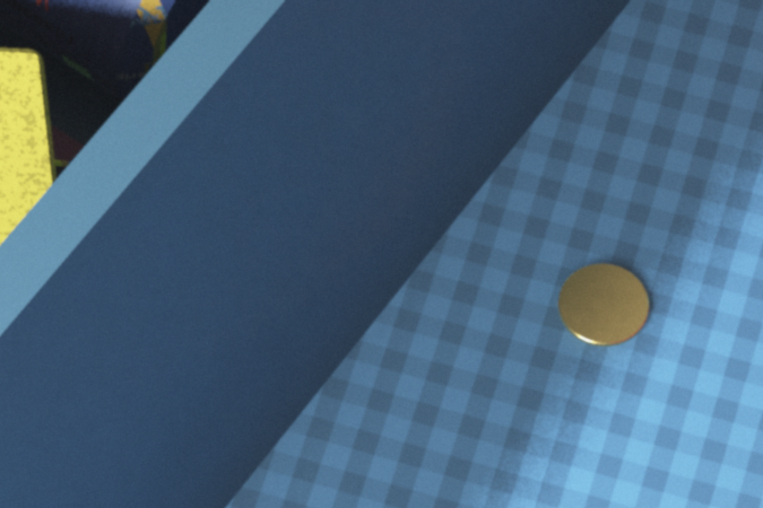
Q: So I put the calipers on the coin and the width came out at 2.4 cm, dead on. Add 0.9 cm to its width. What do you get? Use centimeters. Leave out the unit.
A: 3.3
